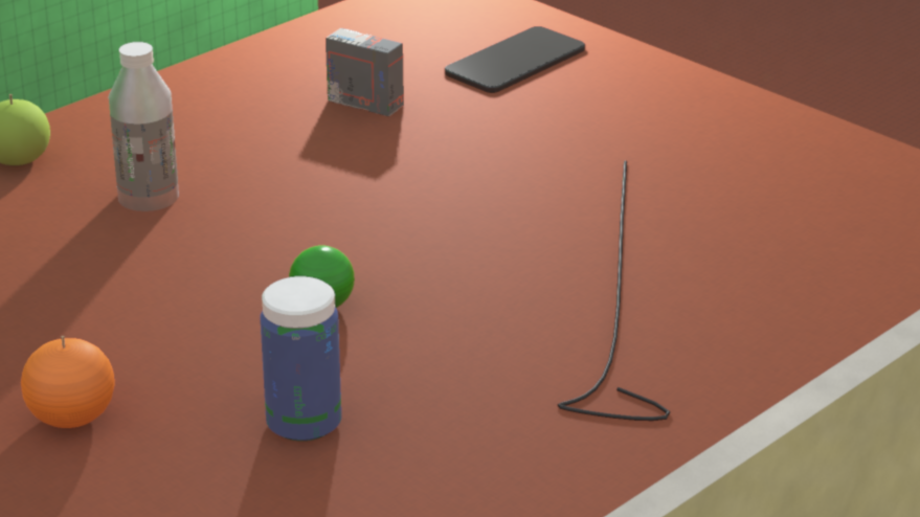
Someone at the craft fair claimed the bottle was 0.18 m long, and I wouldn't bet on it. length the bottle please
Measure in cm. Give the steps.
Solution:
Depth ≈ 194.3 cm
Edge pixels: (135, 42), (149, 211)
Size in pixels = √((149 − 135)² + (211 − 42)²) = 170 px
Focal length ≈ 2080 px
Actual size = depth × size in pixels ÷ focal length = 194.3 × 170 ÷ 2080 = 15.9 cm
